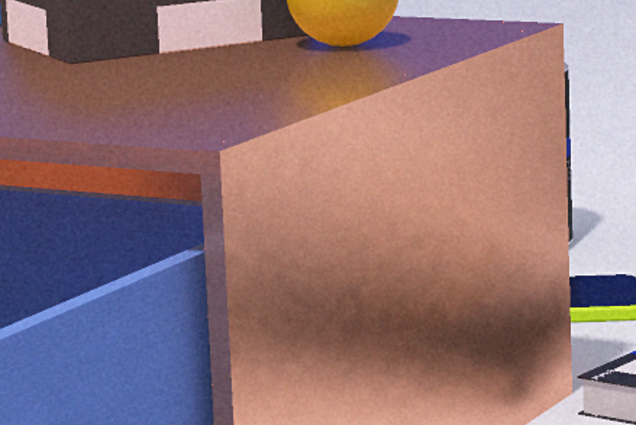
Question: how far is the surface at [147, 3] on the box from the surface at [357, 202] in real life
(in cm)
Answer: 17.7

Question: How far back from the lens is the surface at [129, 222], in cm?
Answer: 111.3

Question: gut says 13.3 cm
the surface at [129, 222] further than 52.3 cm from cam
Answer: yes

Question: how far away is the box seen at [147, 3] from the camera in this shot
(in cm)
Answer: 120.9

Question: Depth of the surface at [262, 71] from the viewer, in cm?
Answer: 115.8

